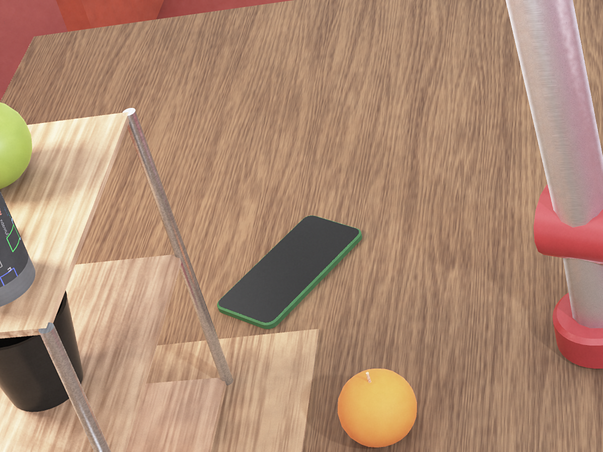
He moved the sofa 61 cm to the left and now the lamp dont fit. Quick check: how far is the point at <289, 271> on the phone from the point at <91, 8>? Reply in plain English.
roughly 178 cm
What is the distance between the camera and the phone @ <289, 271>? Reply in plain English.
144 cm or so.
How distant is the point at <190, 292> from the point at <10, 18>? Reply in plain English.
Close to 255 cm.
